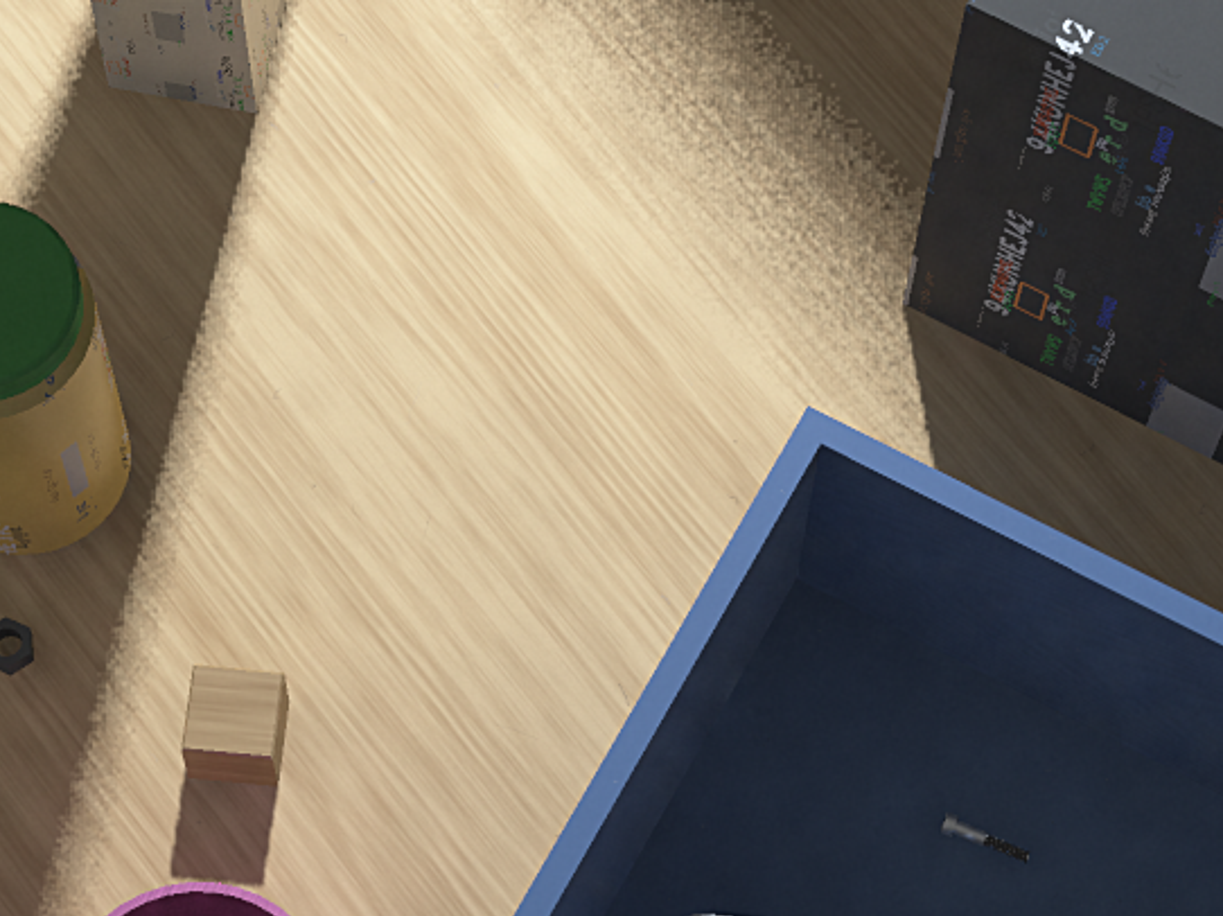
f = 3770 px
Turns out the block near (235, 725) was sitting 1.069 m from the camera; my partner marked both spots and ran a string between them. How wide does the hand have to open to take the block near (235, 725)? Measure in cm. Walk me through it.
Depth = 106.9 cm, as given
Endpoints: (185, 719), (286, 731)
Apparent size = √((286 − 185)² + (731 − 719)²) = 102 px
Physical size = depth × apparent size ÷ focal length = 106.9 × 102 ÷ 3770 = 2.9 cm
